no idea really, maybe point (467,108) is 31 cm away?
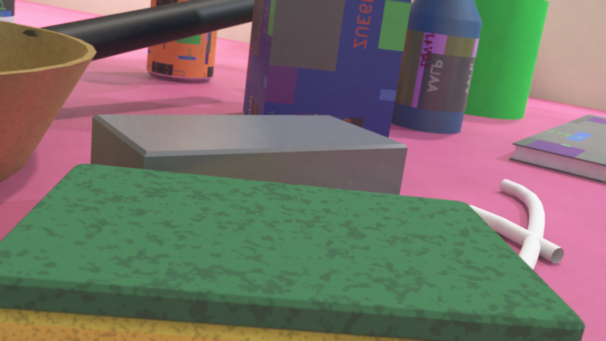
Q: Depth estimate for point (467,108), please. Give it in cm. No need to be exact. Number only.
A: 53
